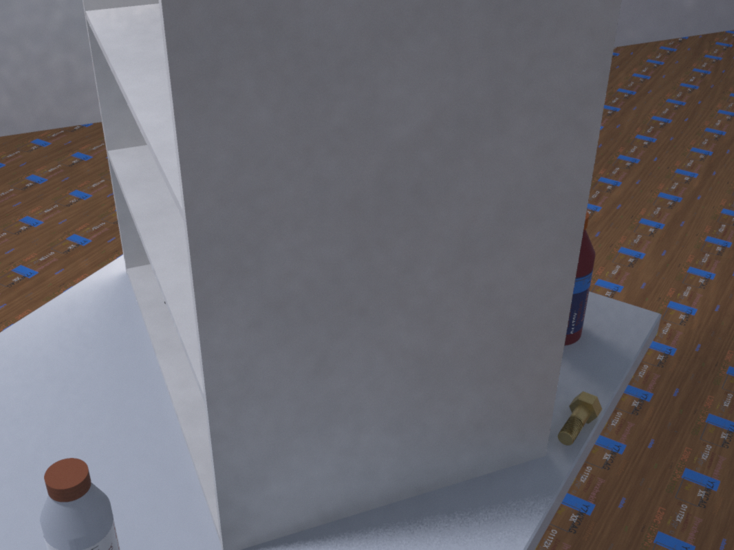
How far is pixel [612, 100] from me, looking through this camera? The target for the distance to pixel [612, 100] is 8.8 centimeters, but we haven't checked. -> 314.9 centimeters
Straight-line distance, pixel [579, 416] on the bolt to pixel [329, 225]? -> 37.2 centimeters
